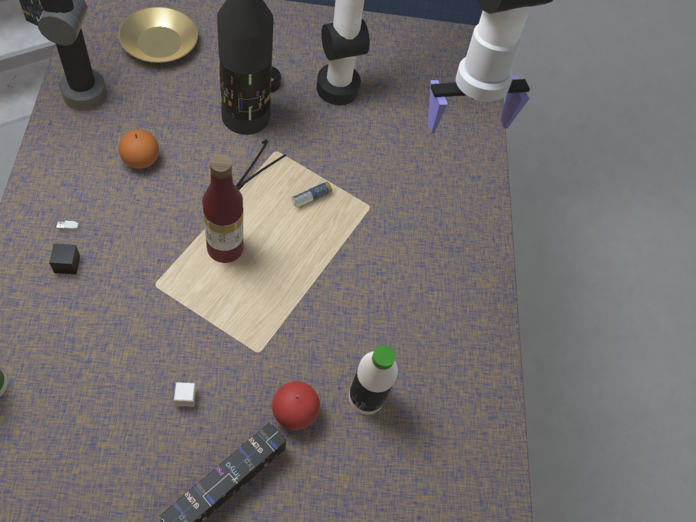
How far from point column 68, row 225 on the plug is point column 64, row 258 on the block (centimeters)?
Around 7.8 centimetres.
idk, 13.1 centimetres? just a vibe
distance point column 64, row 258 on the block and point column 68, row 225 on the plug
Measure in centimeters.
Roughly 7.8 centimetres.
